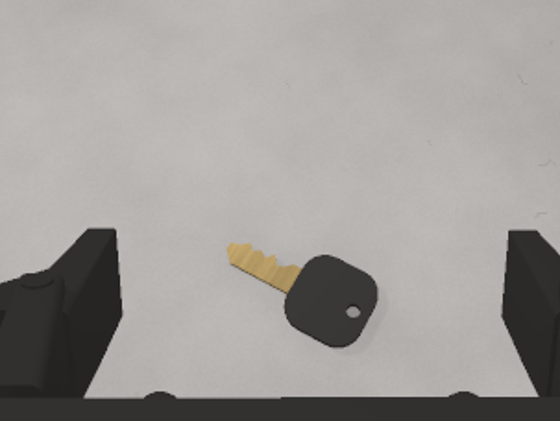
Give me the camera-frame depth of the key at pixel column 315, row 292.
The key at pixel column 315, row 292 sits about 236 mm away.
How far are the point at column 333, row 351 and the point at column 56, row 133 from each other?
About 115 mm, straight-line.
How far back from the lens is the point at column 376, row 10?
Depth: 281 mm.
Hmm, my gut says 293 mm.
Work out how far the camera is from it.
Looks like 281 mm.
